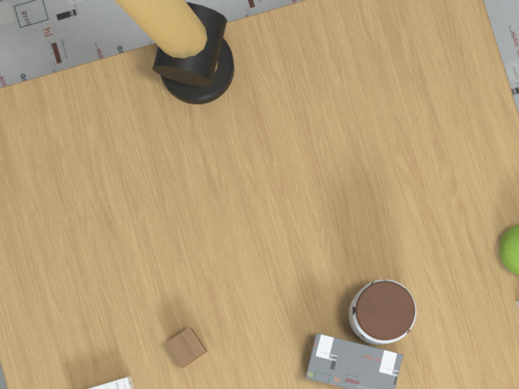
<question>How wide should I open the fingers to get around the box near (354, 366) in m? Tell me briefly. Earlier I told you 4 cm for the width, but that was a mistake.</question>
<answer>Looks like 0.07 m.</answer>
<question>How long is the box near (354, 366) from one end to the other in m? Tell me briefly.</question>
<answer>0.13 m, roughly.</answer>
